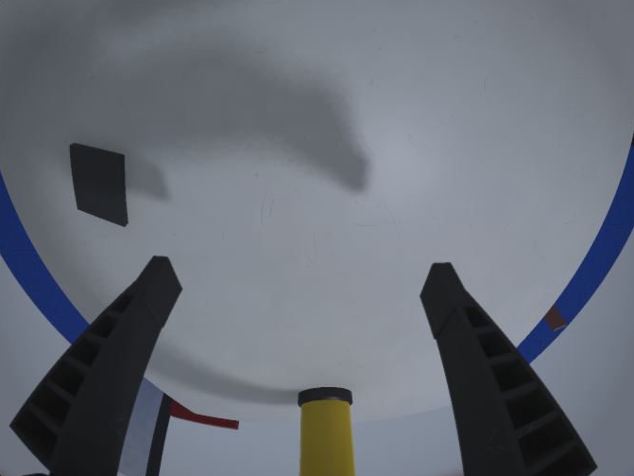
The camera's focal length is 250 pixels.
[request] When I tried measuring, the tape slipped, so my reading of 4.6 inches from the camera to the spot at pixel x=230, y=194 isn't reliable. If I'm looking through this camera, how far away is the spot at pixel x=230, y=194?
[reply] 5.6 inches
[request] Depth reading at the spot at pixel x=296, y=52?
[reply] 3.8 inches
